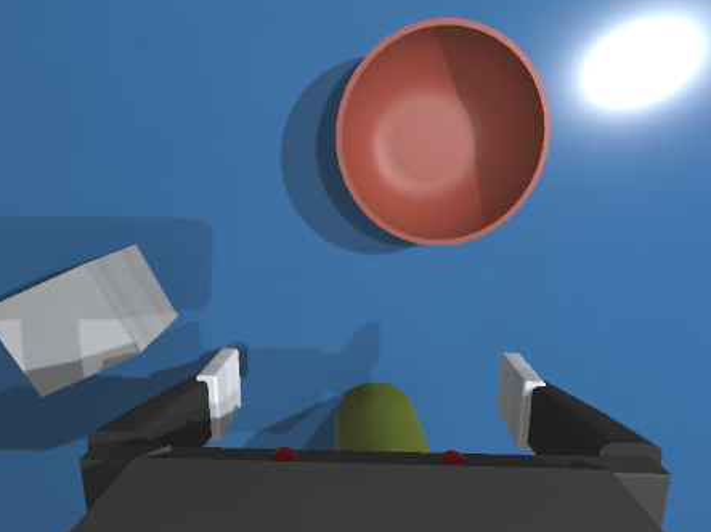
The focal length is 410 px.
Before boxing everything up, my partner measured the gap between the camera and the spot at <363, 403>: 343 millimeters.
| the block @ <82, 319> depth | 266 millimeters |
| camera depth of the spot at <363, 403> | 343 millimeters |
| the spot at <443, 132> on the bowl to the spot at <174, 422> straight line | 275 millimeters |
